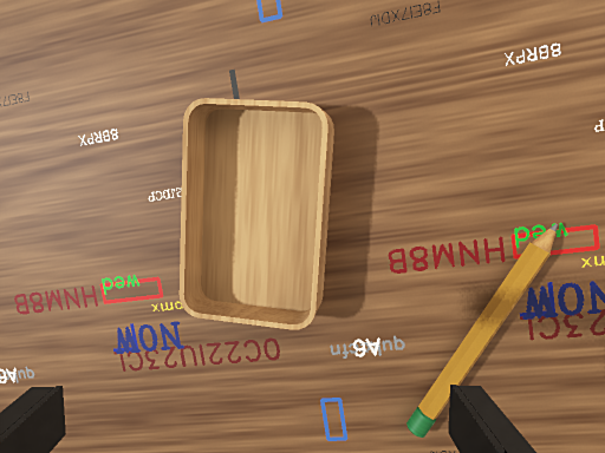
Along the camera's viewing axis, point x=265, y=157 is 22.7 cm out.
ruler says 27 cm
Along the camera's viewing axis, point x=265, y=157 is 27 cm out.
